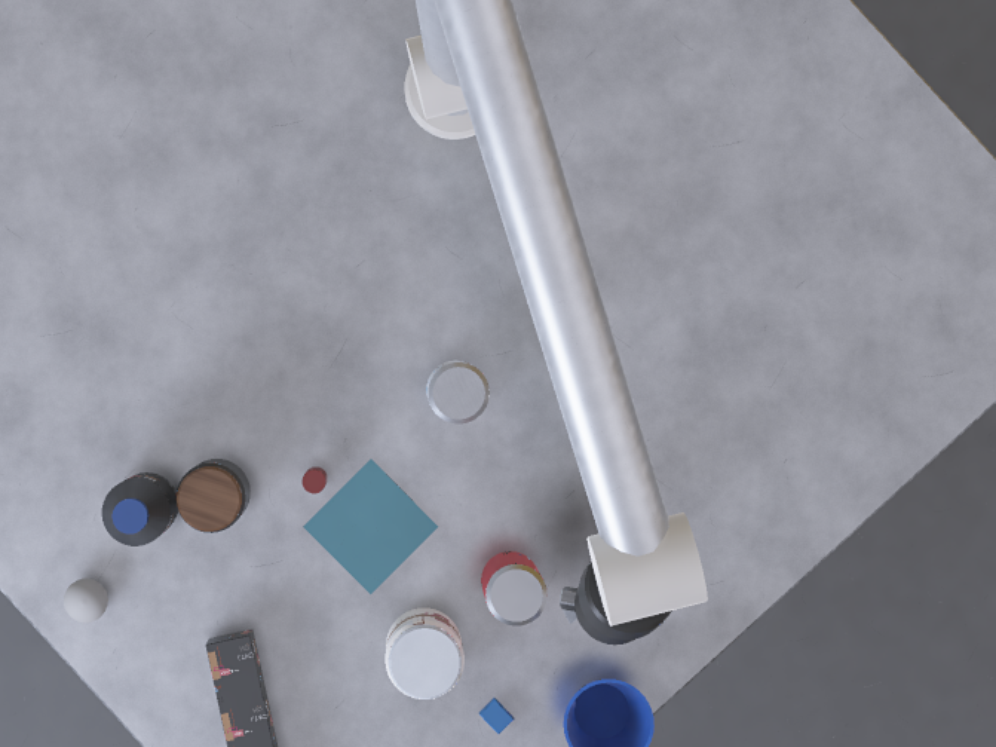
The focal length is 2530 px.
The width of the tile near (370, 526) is 0.09 m.
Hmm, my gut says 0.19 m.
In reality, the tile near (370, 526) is 0.09 m wide.
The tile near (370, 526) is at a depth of 2.3 m.
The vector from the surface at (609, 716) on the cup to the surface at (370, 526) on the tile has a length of 0.28 m.
